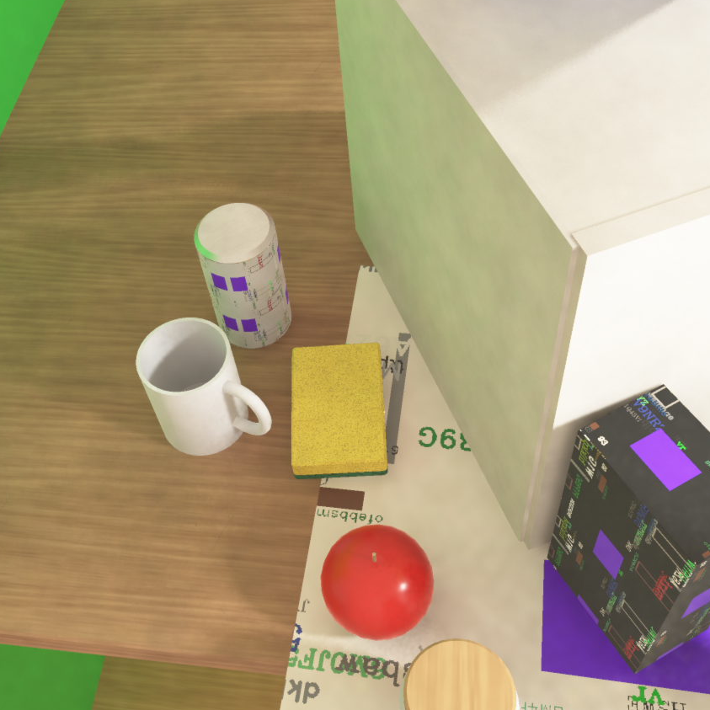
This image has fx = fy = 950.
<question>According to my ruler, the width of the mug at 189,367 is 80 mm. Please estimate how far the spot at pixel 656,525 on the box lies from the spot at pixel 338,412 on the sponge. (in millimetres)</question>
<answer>342 mm.</answer>
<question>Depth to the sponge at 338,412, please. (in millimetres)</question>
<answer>869 mm.</answer>
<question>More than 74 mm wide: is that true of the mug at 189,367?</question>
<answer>Yes.</answer>
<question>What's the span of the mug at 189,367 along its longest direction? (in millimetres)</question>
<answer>129 mm.</answer>
